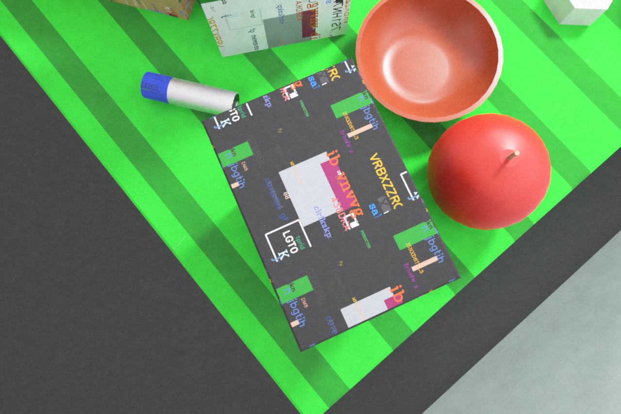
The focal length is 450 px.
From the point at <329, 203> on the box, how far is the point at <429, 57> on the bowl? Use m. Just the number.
0.206

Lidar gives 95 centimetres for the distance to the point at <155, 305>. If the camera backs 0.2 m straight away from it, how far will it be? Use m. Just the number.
1.15

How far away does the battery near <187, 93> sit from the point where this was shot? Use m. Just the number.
0.32

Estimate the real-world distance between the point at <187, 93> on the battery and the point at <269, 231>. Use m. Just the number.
0.188

